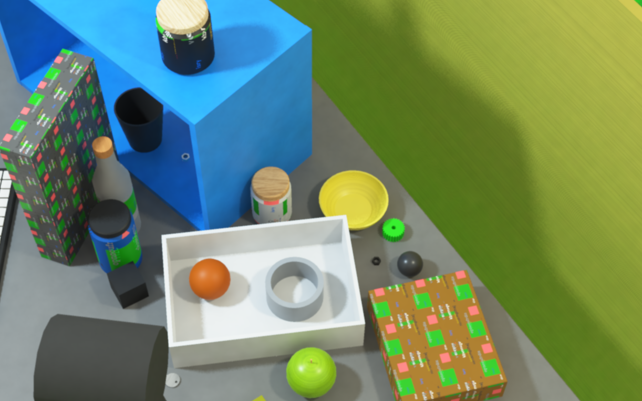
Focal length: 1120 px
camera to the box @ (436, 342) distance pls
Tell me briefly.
Relative to the camera, the box @ (436, 342) sits at a depth of 1.7 meters.
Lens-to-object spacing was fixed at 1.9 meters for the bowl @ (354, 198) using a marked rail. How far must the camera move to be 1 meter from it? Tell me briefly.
That comes to 0.9 meters.
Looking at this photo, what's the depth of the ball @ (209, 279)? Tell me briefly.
Seen from the camera, the ball @ (209, 279) lies at a depth of 1.7 meters.
